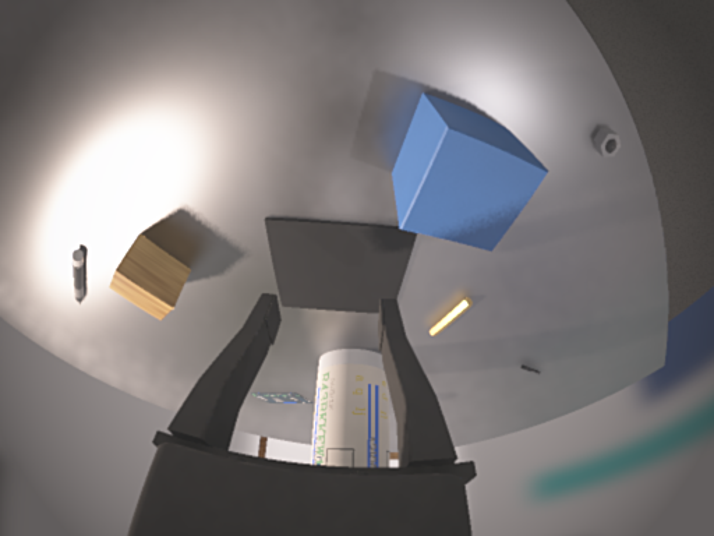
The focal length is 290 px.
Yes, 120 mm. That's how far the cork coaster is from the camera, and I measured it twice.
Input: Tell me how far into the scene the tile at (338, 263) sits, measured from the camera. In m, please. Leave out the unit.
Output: 0.164
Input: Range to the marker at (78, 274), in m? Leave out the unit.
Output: 0.169
